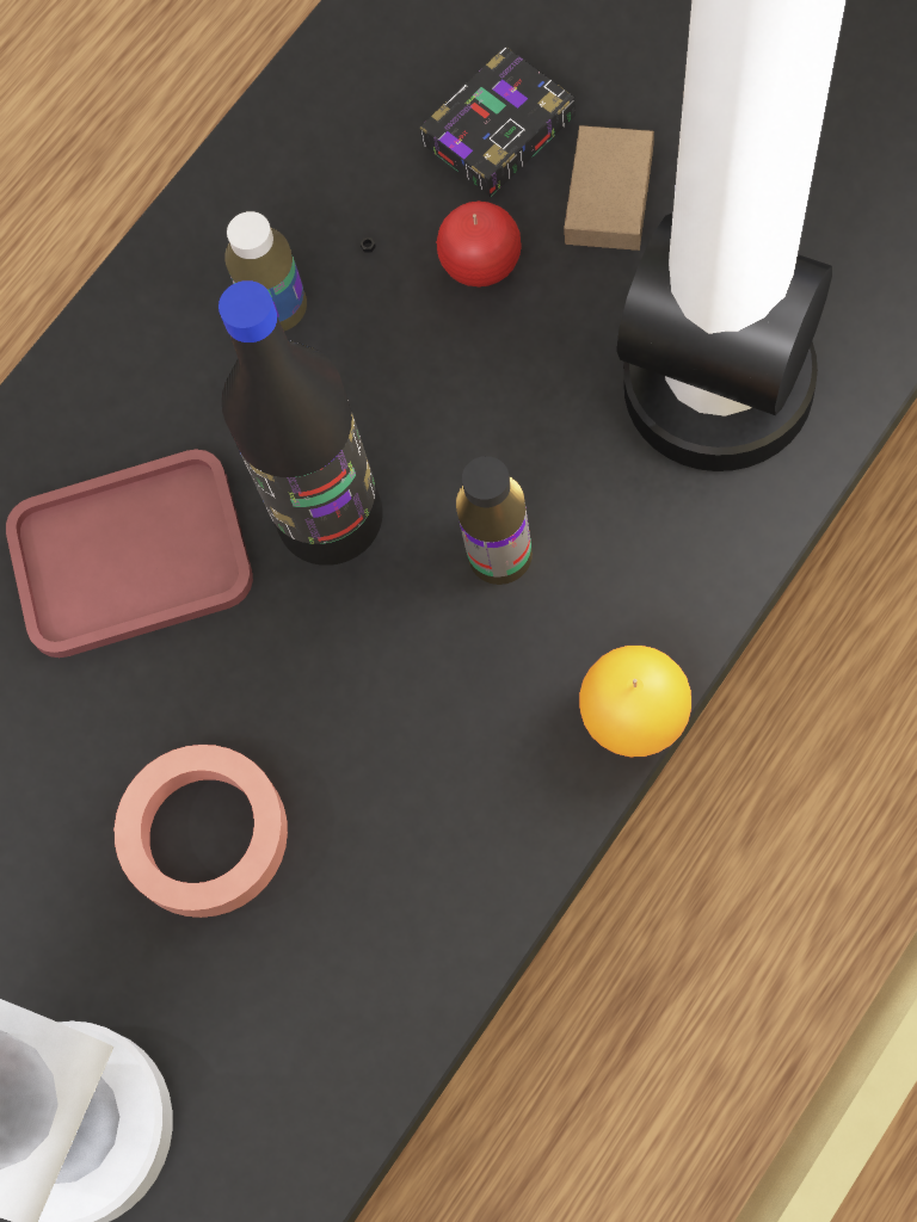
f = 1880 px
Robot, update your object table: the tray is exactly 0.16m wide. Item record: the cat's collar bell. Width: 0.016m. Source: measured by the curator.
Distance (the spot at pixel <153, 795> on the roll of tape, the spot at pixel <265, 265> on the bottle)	0.37m
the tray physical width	0.16m
